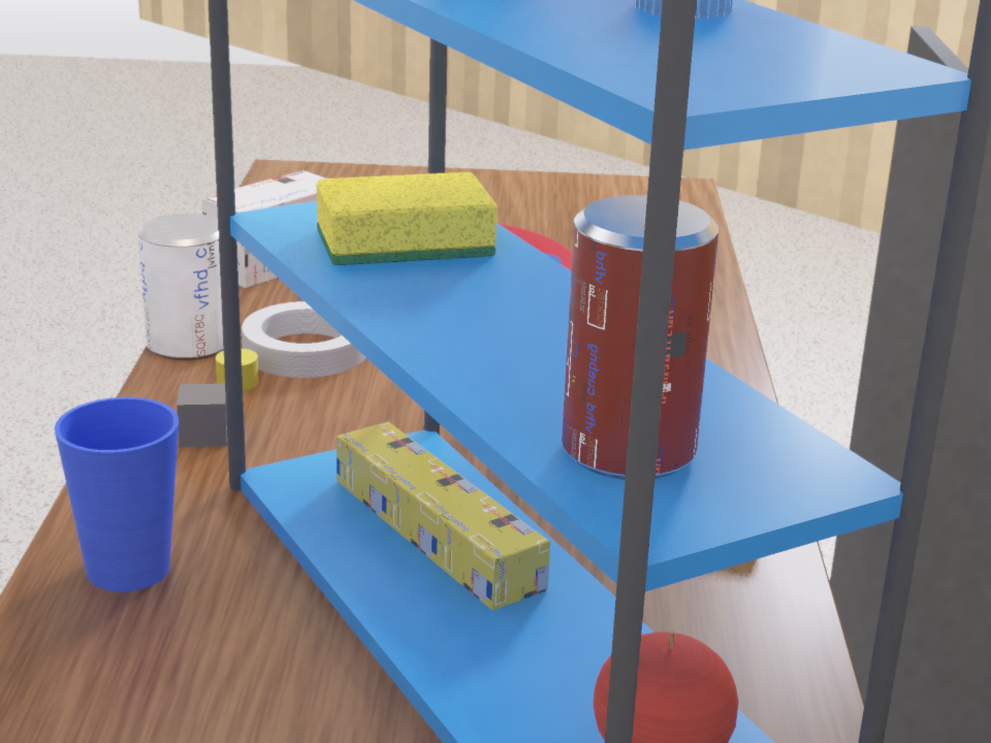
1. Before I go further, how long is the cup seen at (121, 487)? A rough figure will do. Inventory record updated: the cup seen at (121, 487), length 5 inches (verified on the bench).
5 inches
